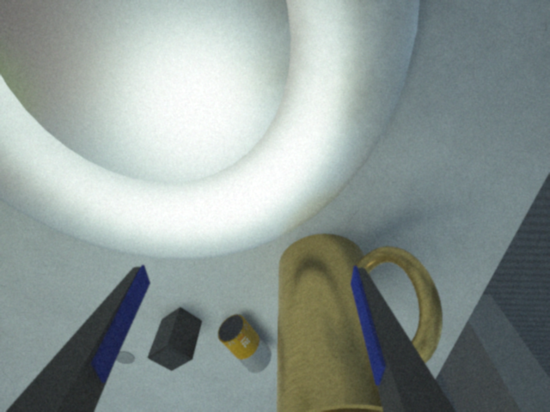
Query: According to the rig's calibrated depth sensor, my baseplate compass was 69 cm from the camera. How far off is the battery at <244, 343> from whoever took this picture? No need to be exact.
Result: Maybe 25 cm.
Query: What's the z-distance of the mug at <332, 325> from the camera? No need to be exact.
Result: Roughly 16 cm.
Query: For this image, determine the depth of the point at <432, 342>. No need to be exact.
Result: The depth is 14 cm.
